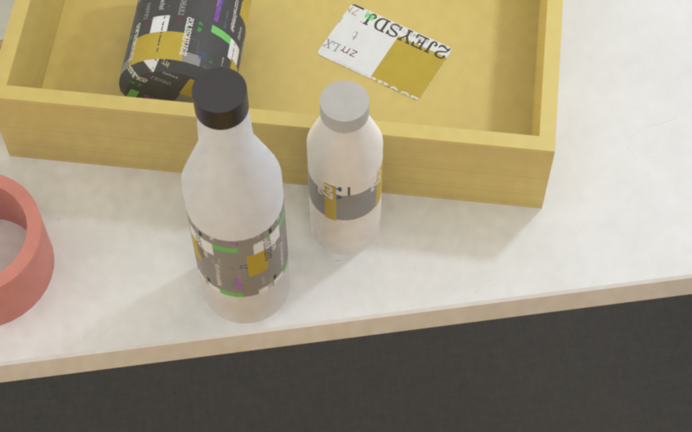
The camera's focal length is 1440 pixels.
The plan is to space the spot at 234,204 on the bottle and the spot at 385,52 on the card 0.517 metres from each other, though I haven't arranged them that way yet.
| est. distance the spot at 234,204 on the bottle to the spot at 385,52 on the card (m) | 0.277 |
